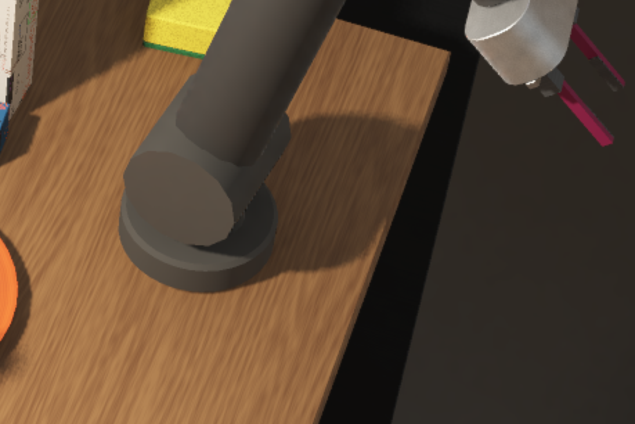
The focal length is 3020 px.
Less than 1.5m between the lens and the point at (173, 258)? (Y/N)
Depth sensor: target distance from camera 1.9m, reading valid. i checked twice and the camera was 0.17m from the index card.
N

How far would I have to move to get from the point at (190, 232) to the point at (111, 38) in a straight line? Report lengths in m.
0.23m

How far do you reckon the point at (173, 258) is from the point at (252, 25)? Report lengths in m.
0.2m

